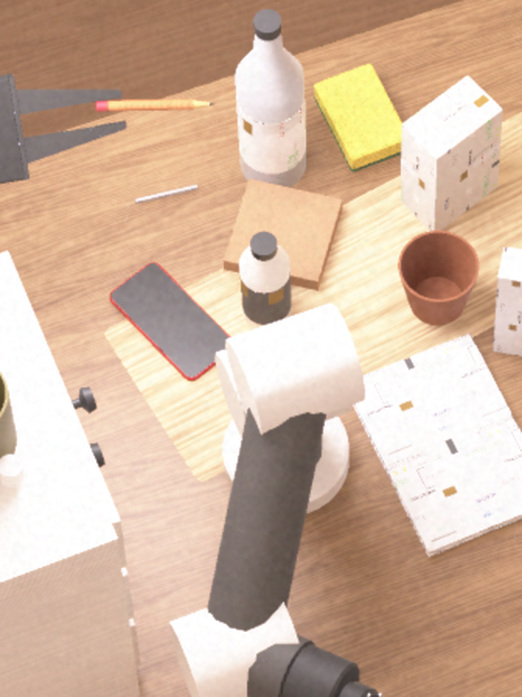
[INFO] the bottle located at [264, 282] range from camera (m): 3.89
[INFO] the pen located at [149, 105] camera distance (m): 3.79
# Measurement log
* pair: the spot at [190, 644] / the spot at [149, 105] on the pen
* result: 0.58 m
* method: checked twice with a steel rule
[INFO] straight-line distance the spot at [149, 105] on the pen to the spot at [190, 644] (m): 0.58
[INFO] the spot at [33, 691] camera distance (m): 3.67
